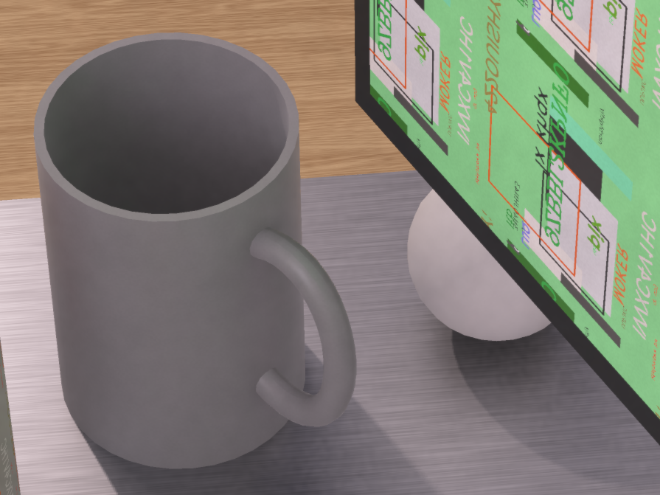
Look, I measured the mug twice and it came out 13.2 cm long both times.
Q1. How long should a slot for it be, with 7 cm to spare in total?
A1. It works out to 20.2 cm.

